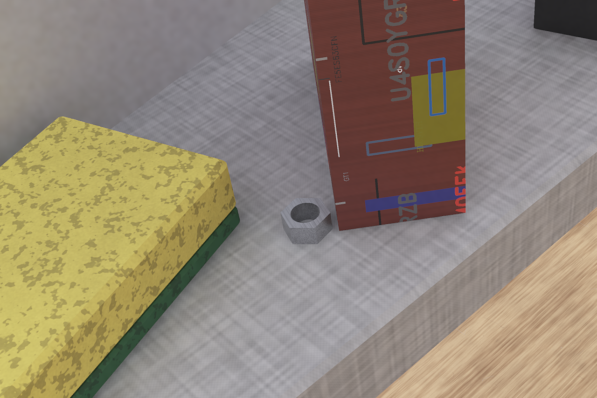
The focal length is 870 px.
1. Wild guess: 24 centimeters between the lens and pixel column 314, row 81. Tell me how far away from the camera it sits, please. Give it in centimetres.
Roughly 31.6 centimeters
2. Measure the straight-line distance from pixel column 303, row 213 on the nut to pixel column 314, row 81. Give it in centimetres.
Roughly 7.4 centimeters
